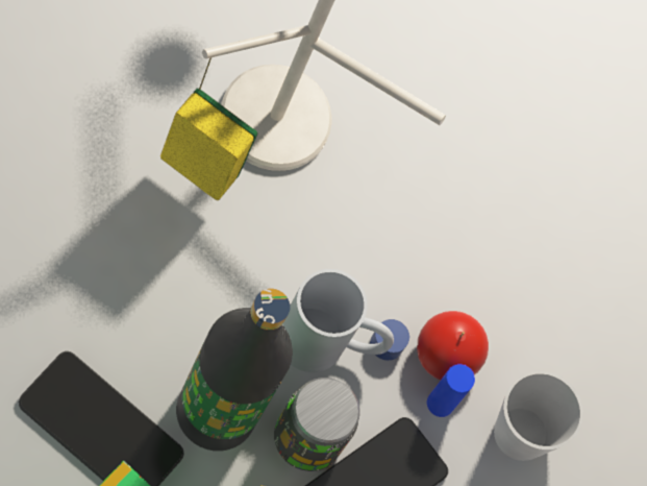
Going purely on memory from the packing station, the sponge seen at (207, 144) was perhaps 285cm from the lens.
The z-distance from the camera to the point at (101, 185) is 233cm.
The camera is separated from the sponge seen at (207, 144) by 221cm.
